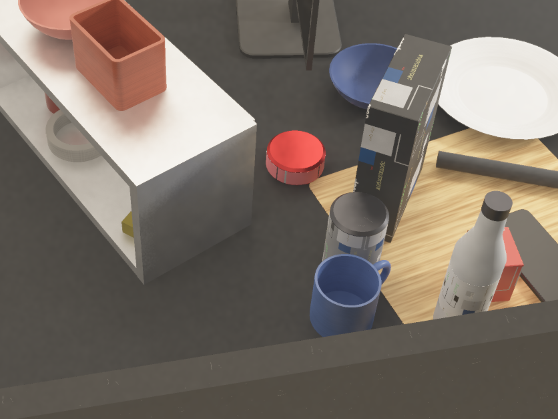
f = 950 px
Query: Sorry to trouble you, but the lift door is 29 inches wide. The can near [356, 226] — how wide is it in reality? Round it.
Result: 3 inches wide.
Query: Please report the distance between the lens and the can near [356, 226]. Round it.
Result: Somewhere near 46 inches.
